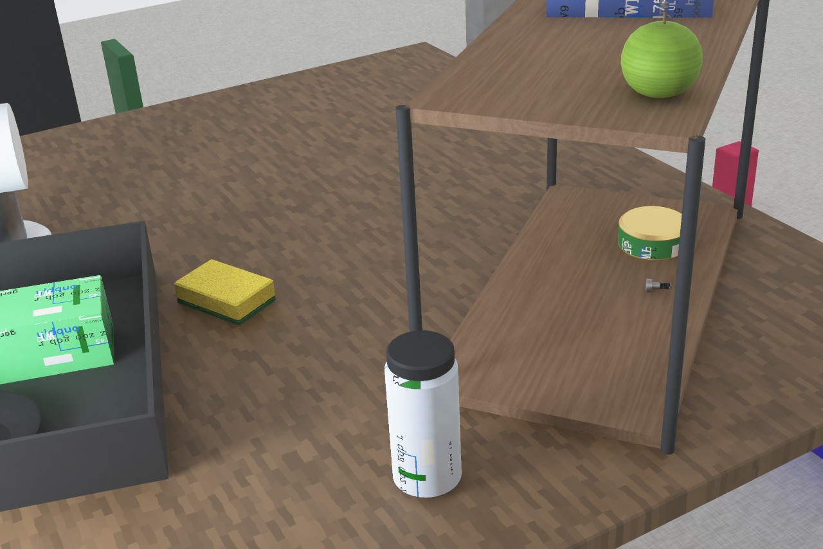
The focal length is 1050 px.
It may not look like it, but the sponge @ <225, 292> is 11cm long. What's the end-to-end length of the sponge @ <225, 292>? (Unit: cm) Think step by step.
Real size ≈ 11.0 cm (your figure)
So the length is 11.0 cm.
